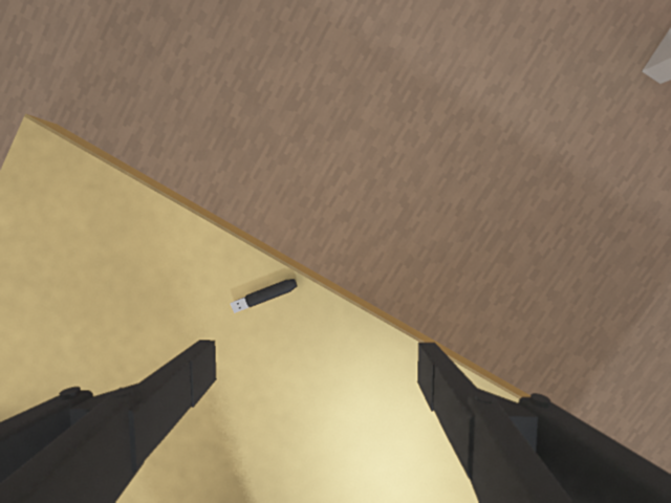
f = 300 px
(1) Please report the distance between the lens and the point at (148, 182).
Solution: around 0.22 metres
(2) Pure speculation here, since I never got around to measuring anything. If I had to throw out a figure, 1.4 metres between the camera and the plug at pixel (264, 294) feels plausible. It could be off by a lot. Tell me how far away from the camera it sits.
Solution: around 0.22 metres
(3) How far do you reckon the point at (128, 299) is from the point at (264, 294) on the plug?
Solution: around 0.11 metres
